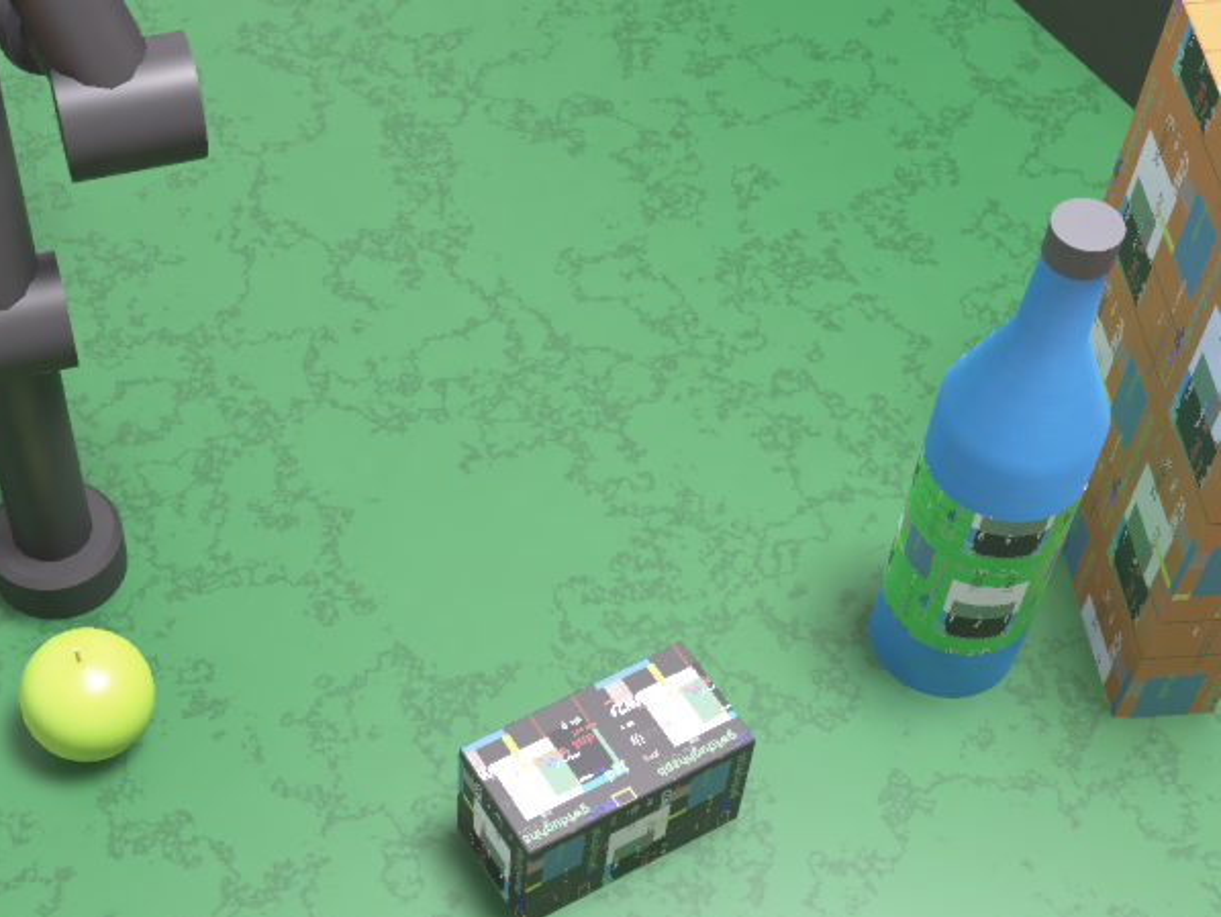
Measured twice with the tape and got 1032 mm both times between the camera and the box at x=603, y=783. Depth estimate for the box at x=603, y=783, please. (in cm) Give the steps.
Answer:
Depth = 103.2 cm (as stated)
Answer: 103.2 cm
